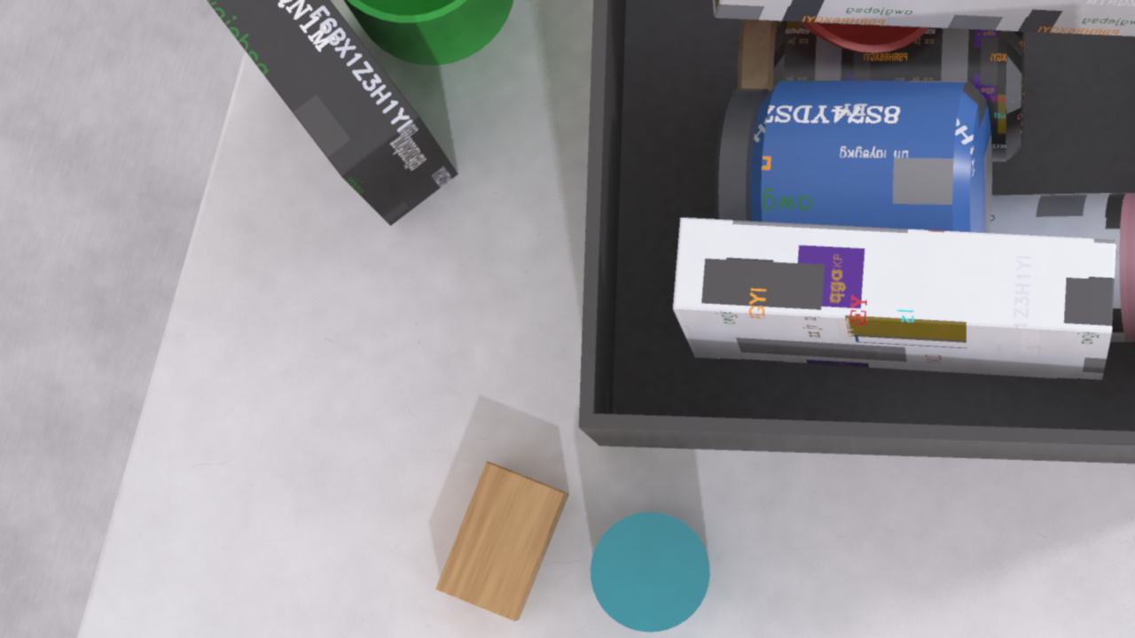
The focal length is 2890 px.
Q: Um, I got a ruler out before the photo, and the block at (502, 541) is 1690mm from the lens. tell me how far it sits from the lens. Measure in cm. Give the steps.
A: Depth = 169.0 cm (given)
There's nothing to calculate: the depth is 169.0 cm.
